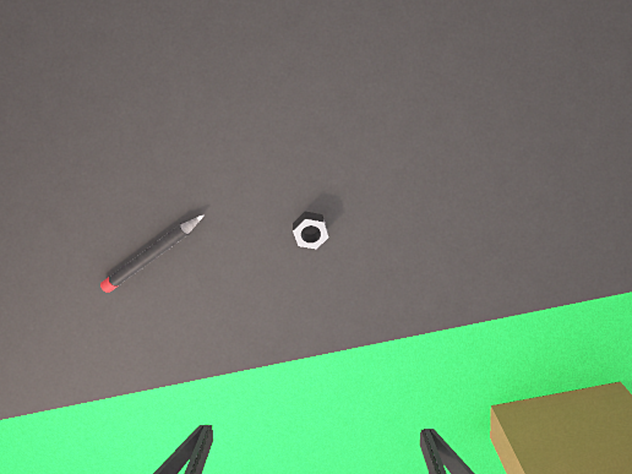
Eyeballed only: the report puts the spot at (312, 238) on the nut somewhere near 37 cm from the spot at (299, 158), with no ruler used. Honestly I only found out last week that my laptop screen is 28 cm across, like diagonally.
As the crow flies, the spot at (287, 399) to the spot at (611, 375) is 159.9 cm.
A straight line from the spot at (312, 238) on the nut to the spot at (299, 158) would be 8.4 cm long.
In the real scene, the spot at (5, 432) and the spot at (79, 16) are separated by 236.2 cm, point to point.
